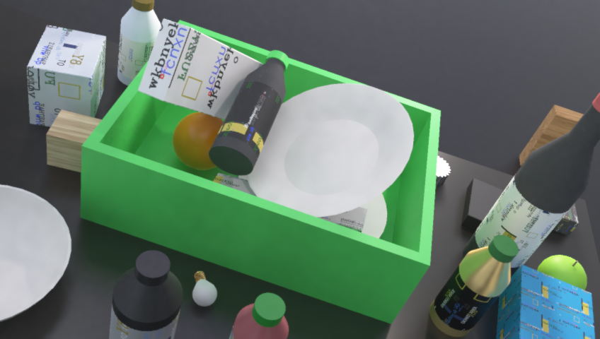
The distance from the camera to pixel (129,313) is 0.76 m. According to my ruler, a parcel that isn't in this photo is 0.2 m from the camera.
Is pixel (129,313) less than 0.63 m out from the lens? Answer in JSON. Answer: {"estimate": false}
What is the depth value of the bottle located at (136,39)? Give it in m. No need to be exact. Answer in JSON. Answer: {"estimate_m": 1.22}
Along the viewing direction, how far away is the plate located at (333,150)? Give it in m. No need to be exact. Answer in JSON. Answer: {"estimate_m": 1.07}
